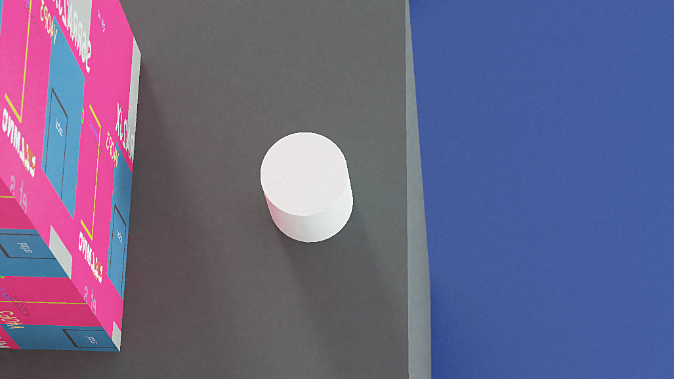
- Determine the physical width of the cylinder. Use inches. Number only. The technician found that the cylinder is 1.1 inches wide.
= 1.1
